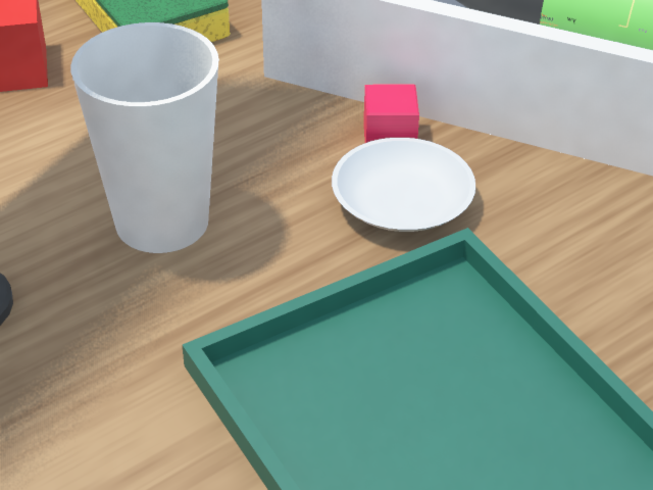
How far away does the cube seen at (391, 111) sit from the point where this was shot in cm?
72.7 centimetres.

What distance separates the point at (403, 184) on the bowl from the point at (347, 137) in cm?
It comes to 5.8 centimetres.

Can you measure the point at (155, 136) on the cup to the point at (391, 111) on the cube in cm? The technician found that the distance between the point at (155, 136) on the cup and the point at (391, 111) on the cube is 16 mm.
I think there's been a mix-up: it looks like 16.5 centimetres, not 16 mm.

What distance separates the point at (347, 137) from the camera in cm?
The depth is 75.9 centimetres.

